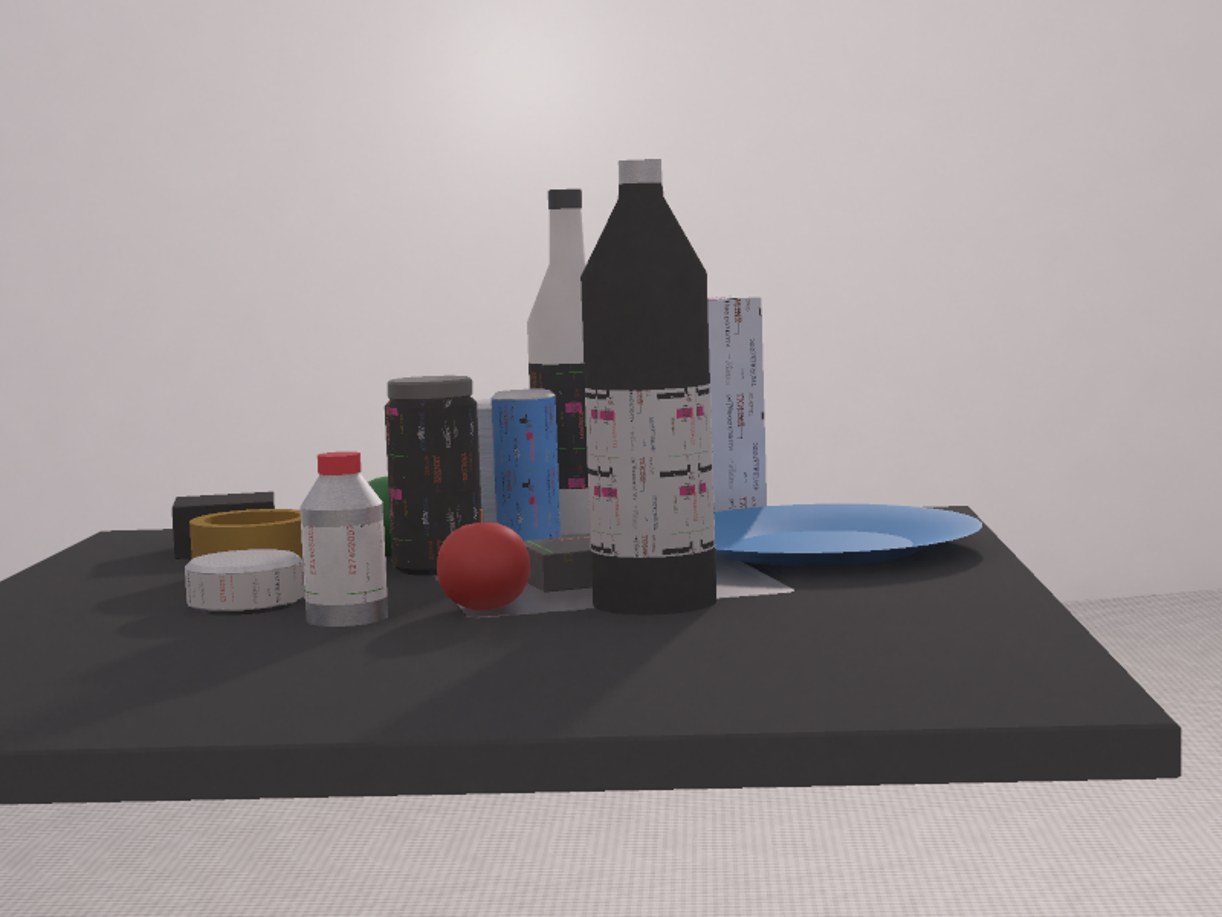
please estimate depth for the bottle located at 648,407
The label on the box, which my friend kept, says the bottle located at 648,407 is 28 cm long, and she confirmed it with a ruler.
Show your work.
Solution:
True span = 28.0 cm, as given
Endpoints: (639, 159), (656, 613)
Apparent span = √((656 - 639)² + (613 - 159)²) = 454 px
Focal length ≈ 1960 px
Depth = focal length · true span / apparent span = 1960 · 28.0 / 454 = 120.9 cm
